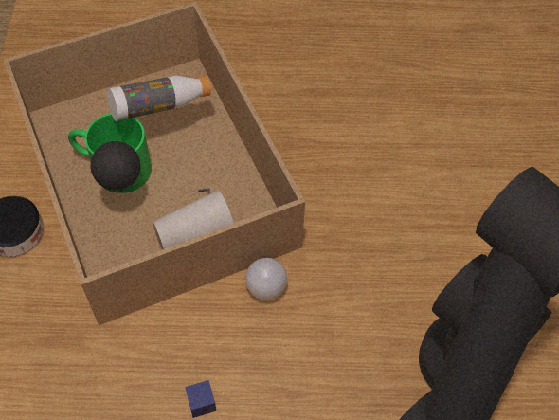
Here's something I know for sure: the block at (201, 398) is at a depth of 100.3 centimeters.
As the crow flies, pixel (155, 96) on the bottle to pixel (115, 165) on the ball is 13.7 centimeters.
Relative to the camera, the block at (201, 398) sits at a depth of 100.3 centimeters.
